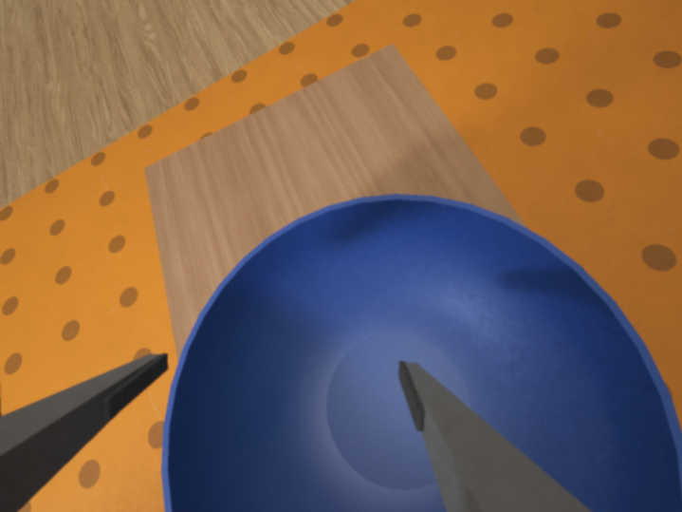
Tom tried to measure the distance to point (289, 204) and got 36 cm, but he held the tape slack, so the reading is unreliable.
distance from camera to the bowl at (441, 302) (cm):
18.9
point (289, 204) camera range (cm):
25
